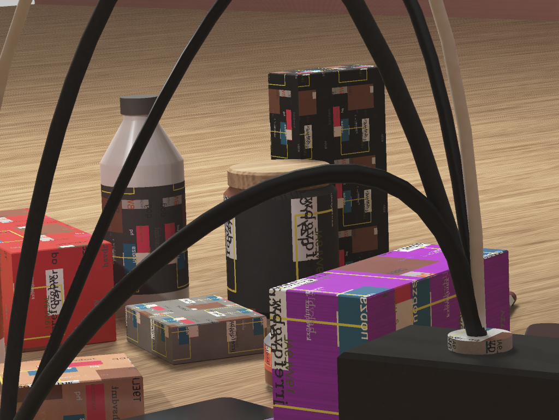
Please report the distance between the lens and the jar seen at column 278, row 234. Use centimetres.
156.9
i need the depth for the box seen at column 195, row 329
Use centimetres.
144.4
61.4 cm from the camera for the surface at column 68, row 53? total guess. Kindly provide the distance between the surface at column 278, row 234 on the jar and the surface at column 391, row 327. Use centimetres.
39.5
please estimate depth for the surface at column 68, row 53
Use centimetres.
441.2
